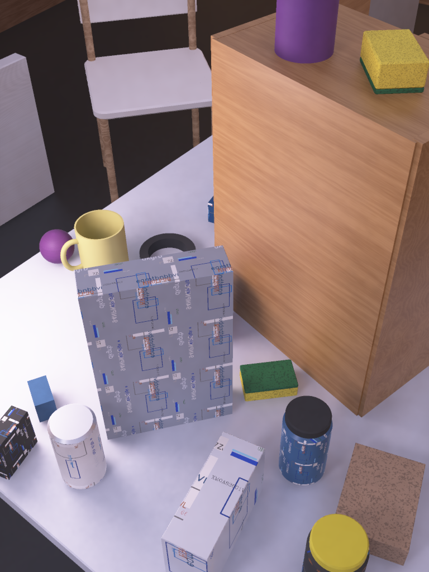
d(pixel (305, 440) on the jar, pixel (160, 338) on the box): 23.5 cm.
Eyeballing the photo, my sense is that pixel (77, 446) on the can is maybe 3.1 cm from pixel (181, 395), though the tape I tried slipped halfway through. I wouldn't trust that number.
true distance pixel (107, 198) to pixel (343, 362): 181.2 cm.
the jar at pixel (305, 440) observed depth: 90.6 cm.
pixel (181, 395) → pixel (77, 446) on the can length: 17.8 cm.
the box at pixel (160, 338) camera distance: 92 cm.
